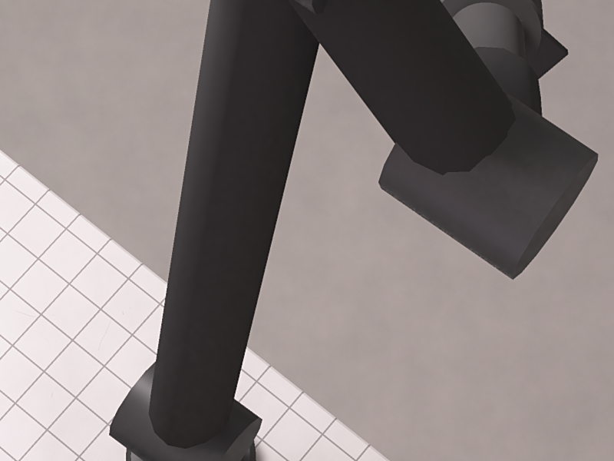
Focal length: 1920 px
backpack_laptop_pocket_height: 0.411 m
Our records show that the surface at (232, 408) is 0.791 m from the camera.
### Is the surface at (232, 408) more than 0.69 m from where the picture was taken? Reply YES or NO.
YES

